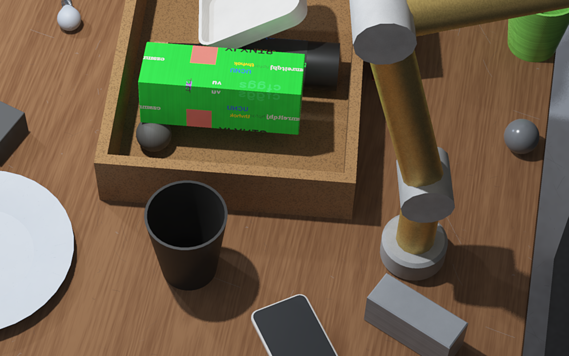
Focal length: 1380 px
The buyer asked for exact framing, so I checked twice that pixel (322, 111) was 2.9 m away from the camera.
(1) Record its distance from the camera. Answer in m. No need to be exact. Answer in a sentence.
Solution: The camera sees pixel (322, 111) at a depth of 2.9 m.
